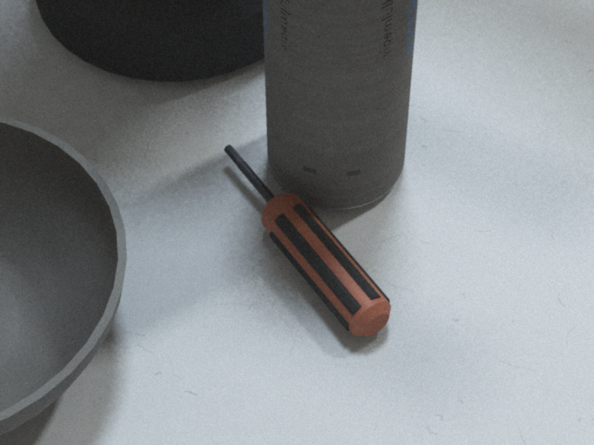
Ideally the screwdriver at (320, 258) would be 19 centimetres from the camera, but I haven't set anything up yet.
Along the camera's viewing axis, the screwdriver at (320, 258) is 54 centimetres out.
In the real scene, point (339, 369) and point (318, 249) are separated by 4.4 centimetres, point to point.
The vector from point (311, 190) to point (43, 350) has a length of 11.5 centimetres.
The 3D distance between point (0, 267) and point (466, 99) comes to 19.7 centimetres.
